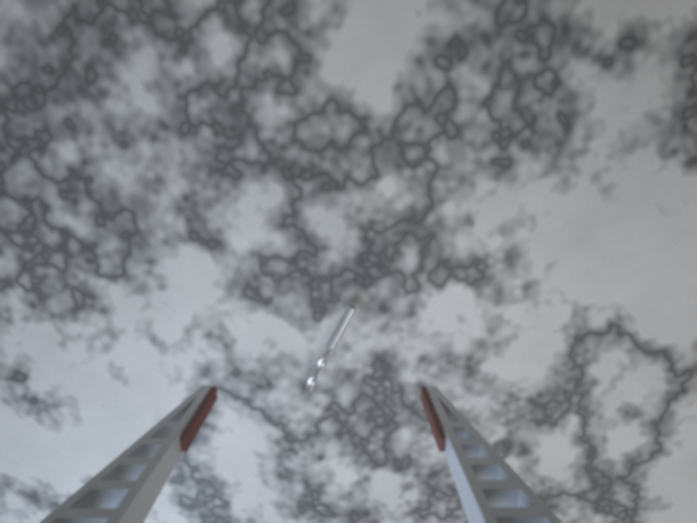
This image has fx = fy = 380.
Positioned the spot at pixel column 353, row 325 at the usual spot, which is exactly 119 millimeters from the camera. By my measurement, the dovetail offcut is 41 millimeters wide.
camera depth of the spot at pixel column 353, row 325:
119 millimeters.
